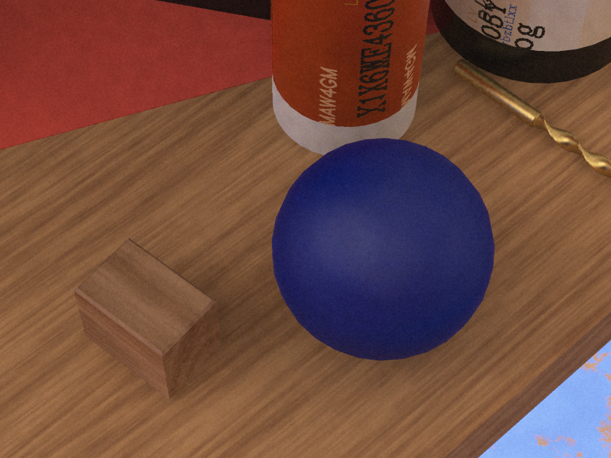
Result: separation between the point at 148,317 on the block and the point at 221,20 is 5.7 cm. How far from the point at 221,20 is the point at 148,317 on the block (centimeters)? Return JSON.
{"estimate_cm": 5.7}
